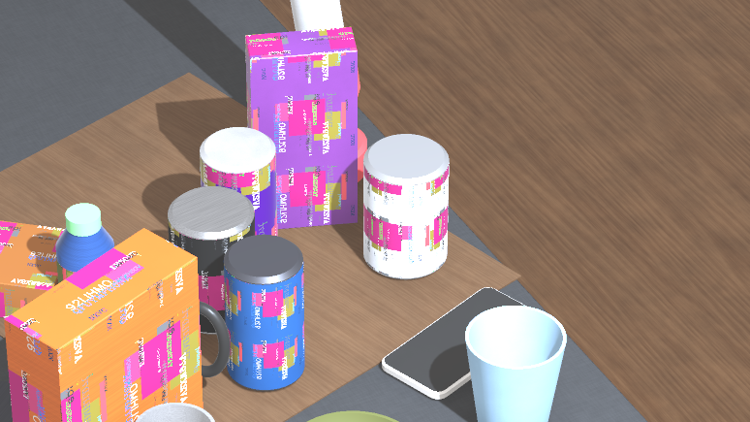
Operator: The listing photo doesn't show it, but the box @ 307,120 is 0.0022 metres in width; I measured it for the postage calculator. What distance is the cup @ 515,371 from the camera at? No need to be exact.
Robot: Its depth is about 2.6 metres.
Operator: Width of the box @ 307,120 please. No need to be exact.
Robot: 0.0022 metres can't be right. It looks like about 0.1 metres.
